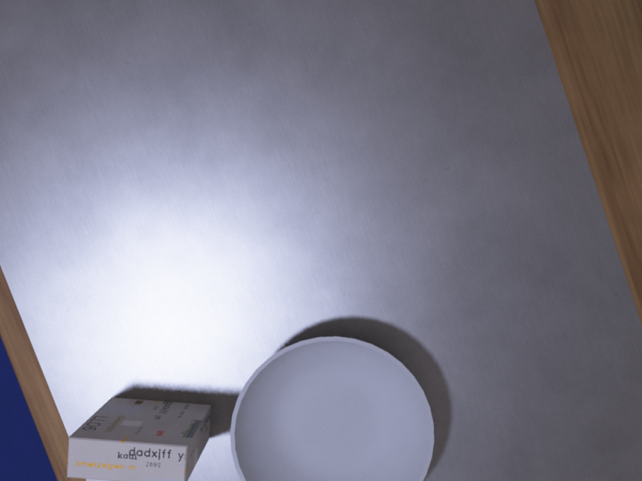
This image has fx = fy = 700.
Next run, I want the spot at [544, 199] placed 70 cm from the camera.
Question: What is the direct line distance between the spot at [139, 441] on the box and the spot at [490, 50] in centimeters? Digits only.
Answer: 35.7

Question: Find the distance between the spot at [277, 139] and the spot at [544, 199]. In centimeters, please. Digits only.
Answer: 19.9

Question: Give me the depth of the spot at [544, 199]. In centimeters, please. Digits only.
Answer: 50.8

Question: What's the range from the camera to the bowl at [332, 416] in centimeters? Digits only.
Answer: 52

